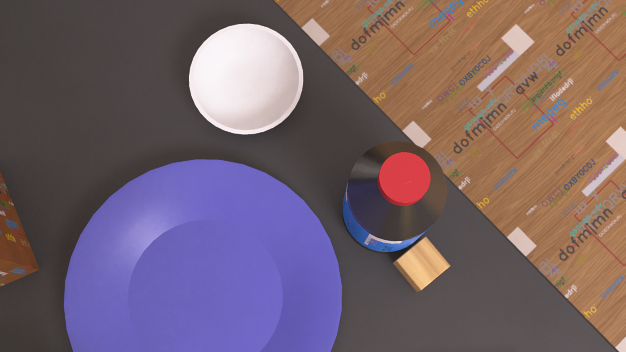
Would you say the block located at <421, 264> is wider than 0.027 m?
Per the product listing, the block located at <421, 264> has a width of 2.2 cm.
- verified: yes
no
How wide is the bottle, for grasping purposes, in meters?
0.045 m
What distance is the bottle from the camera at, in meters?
0.421 m.
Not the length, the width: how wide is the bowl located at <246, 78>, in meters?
0.06 m
